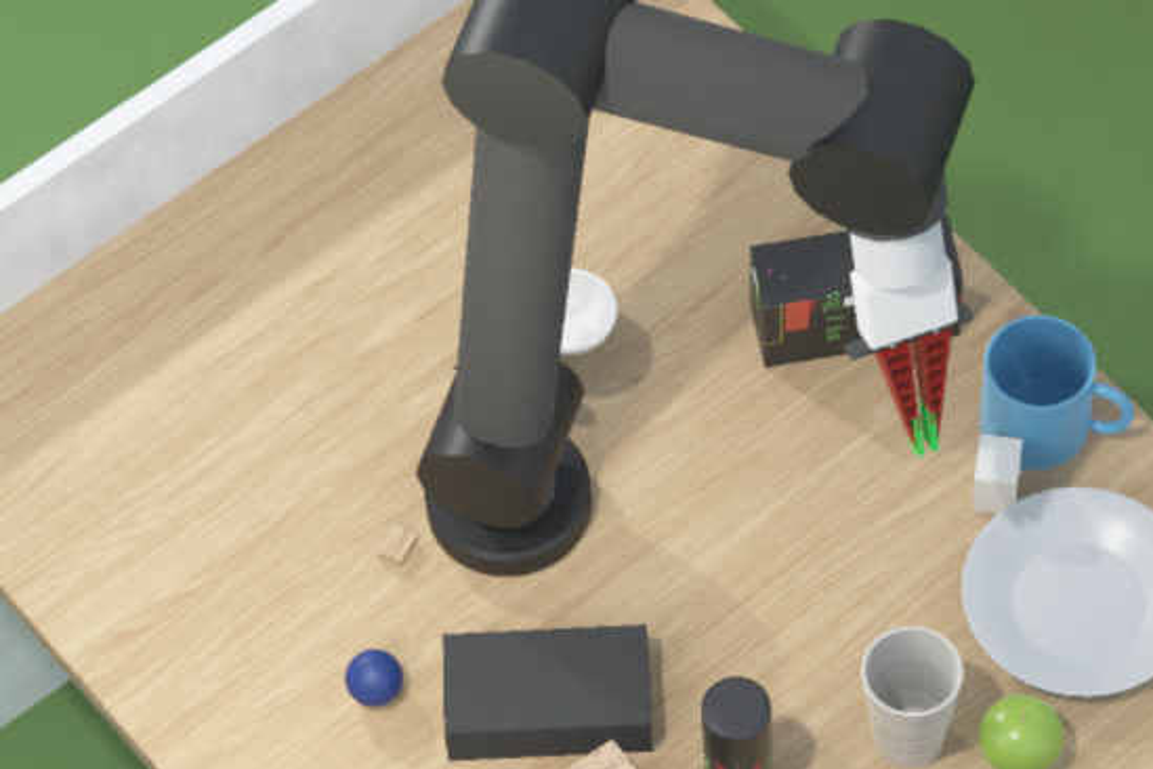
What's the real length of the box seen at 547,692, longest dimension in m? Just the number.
0.16

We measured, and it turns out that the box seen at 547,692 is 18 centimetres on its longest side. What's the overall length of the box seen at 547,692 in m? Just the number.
0.18

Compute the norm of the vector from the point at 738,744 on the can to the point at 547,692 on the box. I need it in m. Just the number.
0.21

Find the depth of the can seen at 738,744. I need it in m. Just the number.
3.54

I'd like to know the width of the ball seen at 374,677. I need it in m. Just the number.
0.05

